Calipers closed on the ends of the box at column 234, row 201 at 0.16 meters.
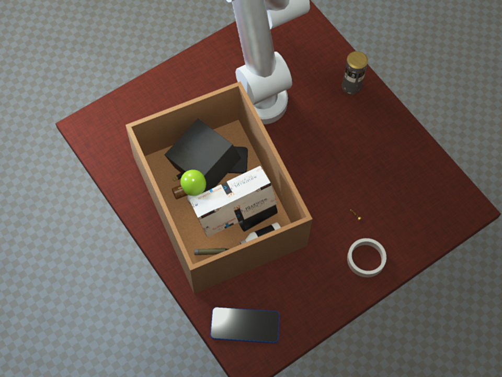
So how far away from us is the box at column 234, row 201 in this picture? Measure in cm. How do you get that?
Real span = 16.0 cm (from the question)
Edge pixels: (197, 218), (270, 184)
Span in pixels = sqrt((270 - 197)^2 + (218 - 184)^2) = 81 px
Focal length: about 840 px
Depth = focal length * real span / span in pixels = 840 * 16.0 / 81 = 165.9 cm
